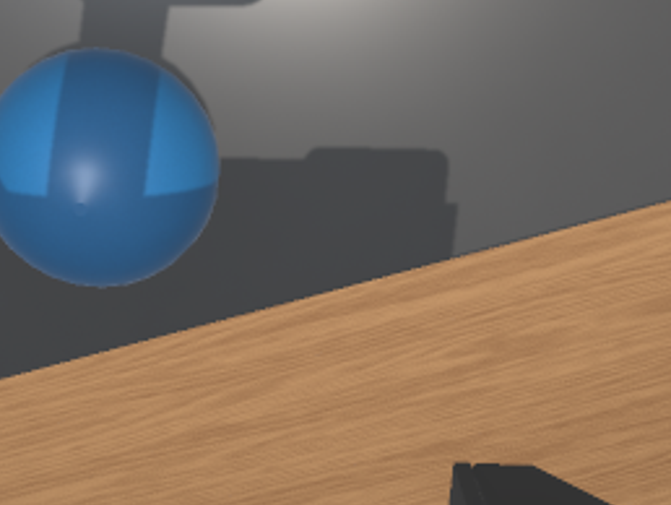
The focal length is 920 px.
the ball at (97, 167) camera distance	19 centimeters.
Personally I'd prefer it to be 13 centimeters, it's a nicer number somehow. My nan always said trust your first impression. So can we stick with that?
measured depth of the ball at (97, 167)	19 centimeters.
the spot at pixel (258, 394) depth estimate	115 centimeters.
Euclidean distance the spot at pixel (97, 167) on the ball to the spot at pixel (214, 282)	8 centimeters.
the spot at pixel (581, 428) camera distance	121 centimeters.
